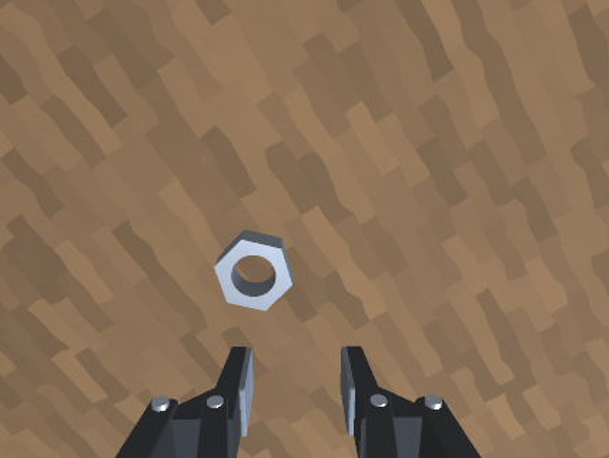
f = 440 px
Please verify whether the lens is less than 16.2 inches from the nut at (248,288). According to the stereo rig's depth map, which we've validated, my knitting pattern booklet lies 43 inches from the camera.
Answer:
yes
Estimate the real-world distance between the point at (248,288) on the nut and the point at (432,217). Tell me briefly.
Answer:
Roughly 4.5 inches in a straight line.
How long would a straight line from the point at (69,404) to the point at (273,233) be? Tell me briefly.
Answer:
Around 7.1 inches, point to point.
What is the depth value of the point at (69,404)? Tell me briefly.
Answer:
About 11.3 inches from the camera.
